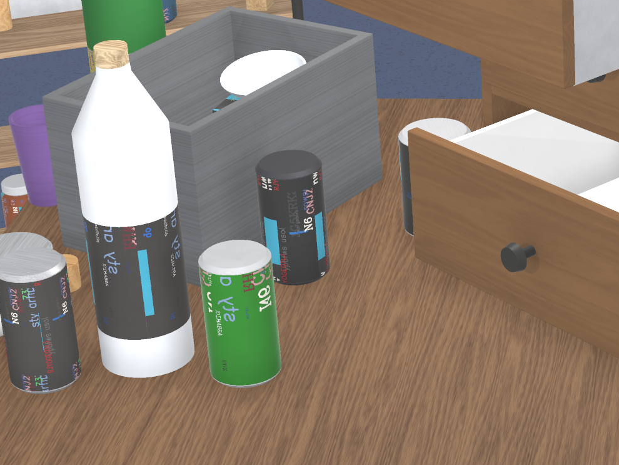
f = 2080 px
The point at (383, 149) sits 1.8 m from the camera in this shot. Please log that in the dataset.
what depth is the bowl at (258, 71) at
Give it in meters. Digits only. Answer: 1.72
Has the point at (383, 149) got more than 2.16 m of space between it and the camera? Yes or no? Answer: no
